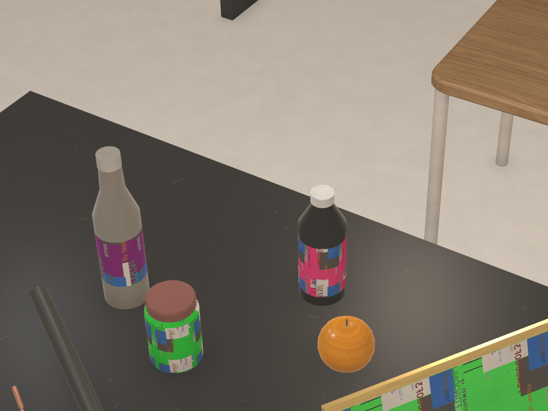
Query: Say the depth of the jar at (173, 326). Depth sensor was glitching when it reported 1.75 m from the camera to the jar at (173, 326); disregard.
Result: ~1.44 m.
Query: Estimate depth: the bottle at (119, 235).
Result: ~1.5 m.
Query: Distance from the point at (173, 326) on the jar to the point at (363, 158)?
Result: ~1.48 m.
